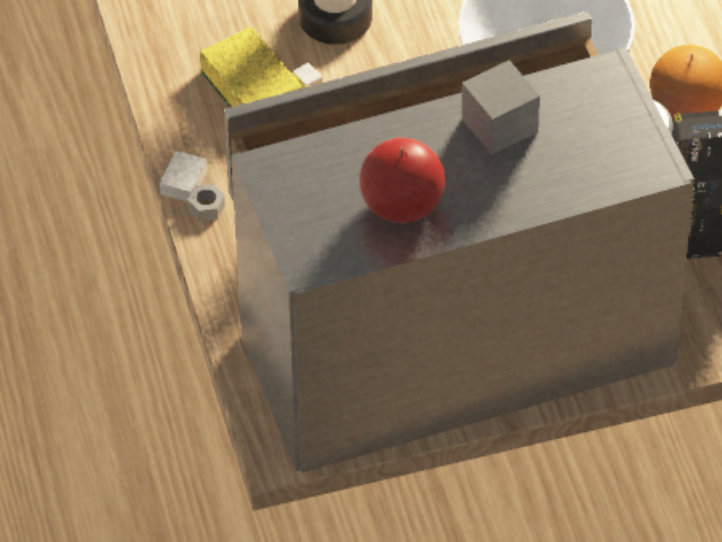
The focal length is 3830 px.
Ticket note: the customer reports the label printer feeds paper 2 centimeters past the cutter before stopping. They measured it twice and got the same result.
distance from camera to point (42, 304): 482 centimeters.
